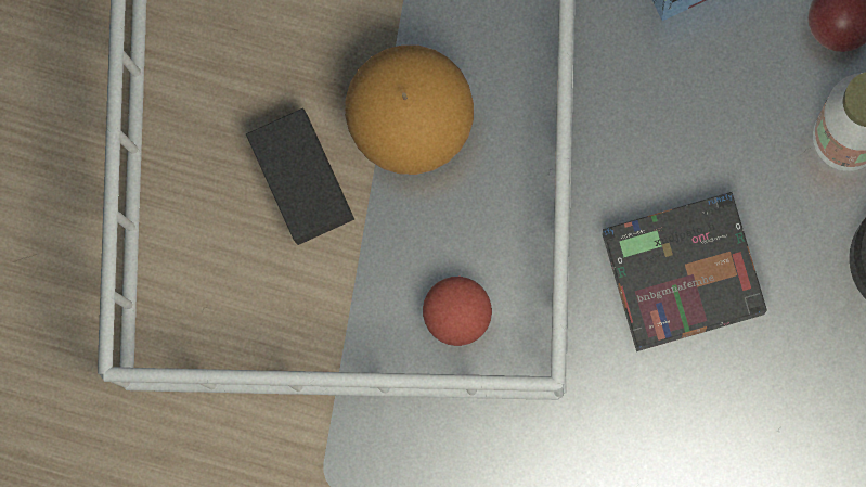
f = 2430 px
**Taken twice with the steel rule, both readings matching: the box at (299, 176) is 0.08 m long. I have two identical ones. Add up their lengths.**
That would be 0.16 m.

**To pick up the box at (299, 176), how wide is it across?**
0.04 m

